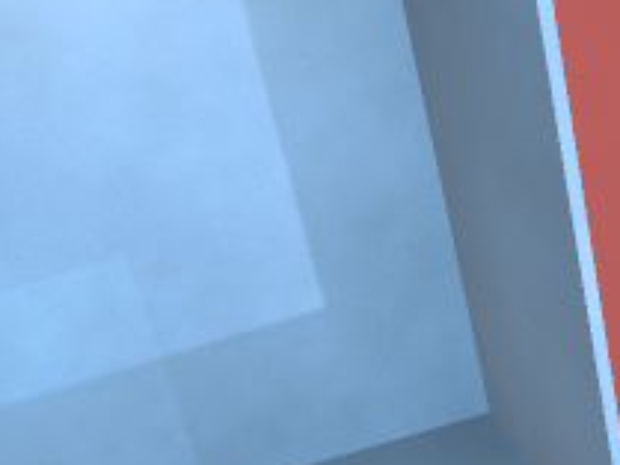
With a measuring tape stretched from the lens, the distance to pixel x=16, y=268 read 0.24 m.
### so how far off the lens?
0.24 m

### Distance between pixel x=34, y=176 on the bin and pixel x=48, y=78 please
about 0.023 m

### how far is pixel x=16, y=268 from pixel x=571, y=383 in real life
about 0.12 m

